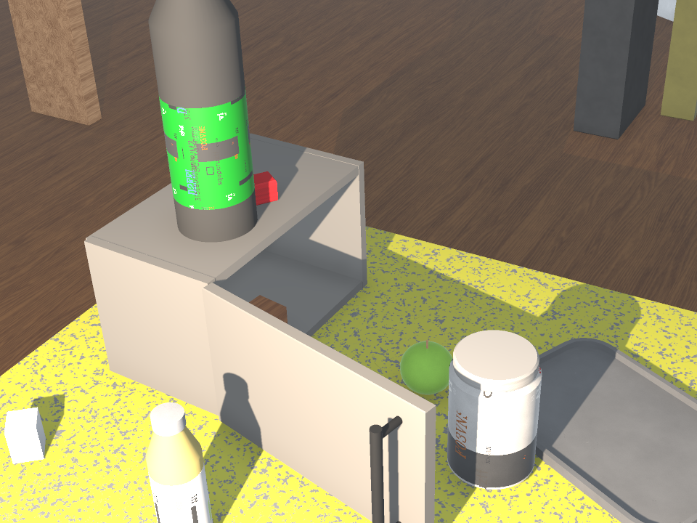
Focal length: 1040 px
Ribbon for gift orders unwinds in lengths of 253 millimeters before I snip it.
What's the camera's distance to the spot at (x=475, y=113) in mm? 3670 millimeters
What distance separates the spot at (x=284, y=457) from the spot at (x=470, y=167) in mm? 2367 millimeters
